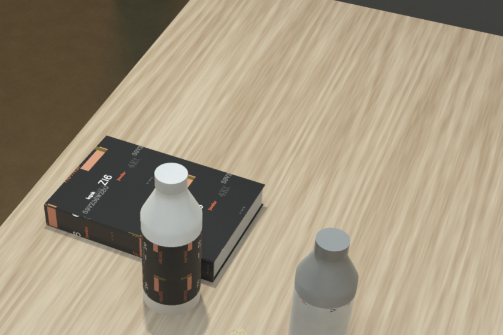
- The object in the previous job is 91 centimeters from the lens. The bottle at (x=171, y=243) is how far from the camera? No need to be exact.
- around 86 centimeters
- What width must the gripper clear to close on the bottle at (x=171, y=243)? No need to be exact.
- around 6 centimeters
